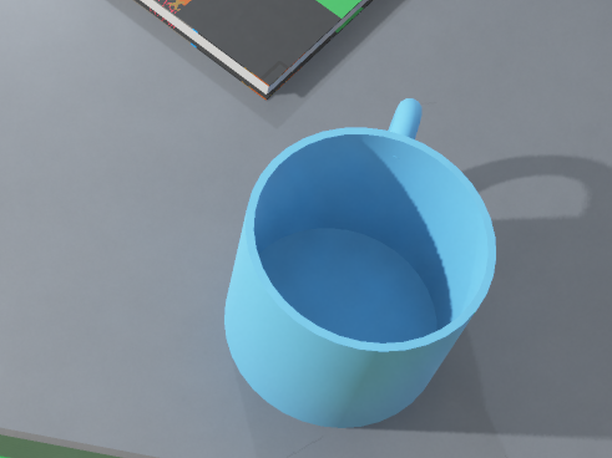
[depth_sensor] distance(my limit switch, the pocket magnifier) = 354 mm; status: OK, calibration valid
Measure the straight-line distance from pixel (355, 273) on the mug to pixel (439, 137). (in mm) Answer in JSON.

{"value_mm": 85}

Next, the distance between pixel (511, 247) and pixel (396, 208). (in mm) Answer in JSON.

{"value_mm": 67}

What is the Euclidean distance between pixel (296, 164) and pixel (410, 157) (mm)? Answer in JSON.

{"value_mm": 43}

